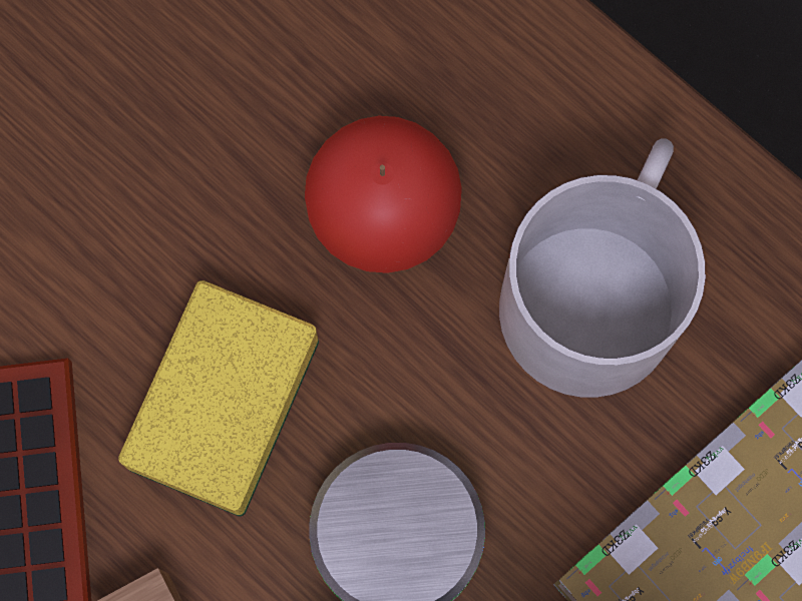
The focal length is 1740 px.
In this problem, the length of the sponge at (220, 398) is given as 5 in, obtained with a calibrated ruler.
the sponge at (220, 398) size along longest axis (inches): 5
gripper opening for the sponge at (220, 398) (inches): 3
